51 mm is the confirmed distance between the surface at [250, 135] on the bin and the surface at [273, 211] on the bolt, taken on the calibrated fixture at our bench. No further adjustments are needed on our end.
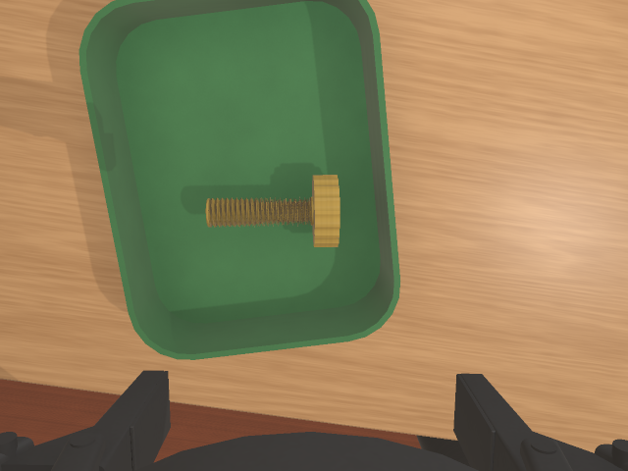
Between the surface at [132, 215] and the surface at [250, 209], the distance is 70 mm.
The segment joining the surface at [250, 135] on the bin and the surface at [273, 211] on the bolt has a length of 51 mm.
